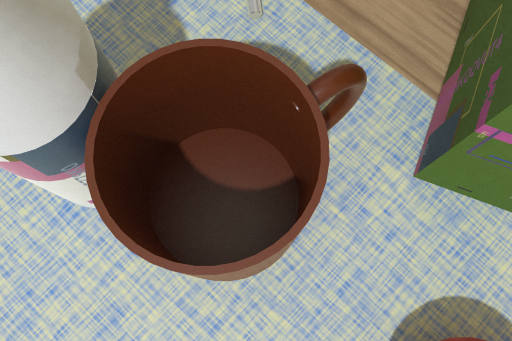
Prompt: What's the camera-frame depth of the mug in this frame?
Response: 28.8 cm.

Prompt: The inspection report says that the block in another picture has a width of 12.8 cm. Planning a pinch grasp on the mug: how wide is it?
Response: 8.5 cm.

